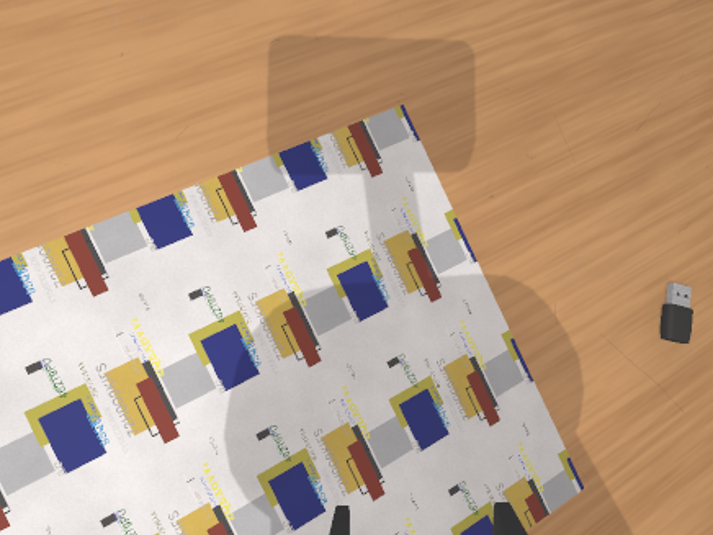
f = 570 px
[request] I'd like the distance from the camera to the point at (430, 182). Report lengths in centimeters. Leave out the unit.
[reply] 27.9
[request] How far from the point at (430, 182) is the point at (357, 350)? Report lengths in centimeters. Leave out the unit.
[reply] 8.9
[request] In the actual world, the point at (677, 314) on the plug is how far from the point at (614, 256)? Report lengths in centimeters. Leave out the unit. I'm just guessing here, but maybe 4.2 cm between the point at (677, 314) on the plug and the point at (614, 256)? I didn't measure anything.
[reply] 4.5
